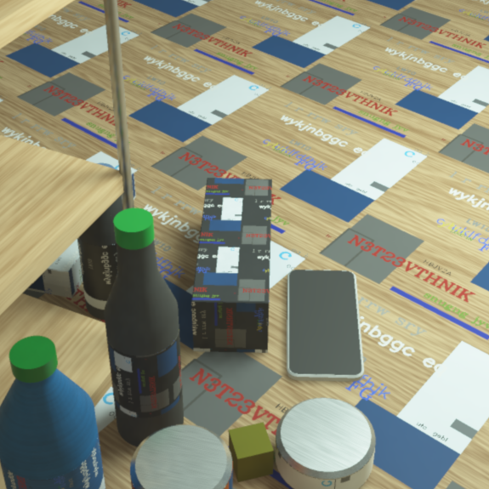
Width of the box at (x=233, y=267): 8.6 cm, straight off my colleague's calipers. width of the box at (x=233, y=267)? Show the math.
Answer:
Real size ≈ 8.6 cm (from the question)
No estimate is needed, so the answer is 8.6 cm.
